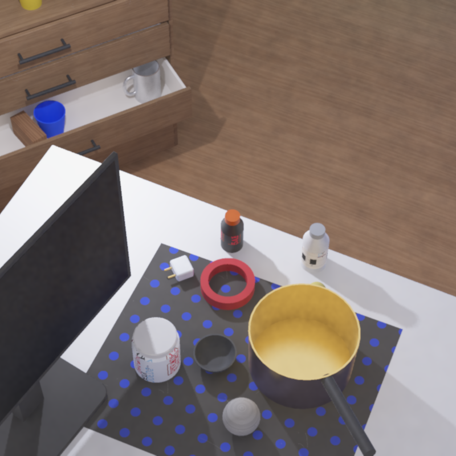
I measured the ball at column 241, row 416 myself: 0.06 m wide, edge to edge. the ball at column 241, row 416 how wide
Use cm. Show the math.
Physical size ~ 6.0 cm, as given
There's nothing to calculate: the width is 6.0 cm.
